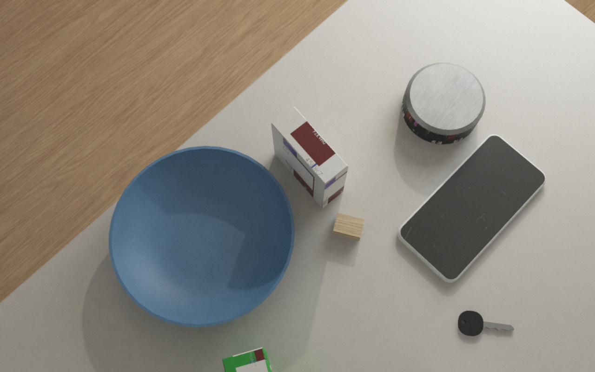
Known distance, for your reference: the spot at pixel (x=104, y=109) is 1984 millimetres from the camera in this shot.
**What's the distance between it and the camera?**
1984 millimetres

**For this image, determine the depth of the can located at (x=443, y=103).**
902 millimetres

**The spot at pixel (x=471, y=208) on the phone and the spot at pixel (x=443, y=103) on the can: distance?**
158 millimetres

